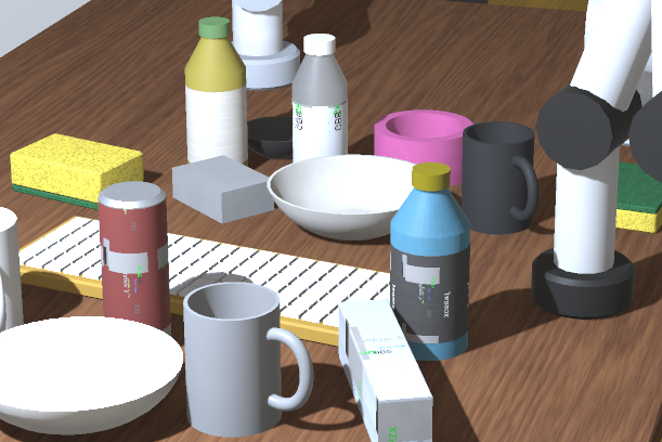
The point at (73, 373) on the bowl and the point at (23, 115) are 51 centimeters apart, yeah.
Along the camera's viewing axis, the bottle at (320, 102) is 146 centimeters out.
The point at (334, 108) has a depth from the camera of 147 centimeters.
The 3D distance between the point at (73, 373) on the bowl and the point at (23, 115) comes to 51 centimeters.
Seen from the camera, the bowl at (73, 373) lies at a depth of 119 centimeters.
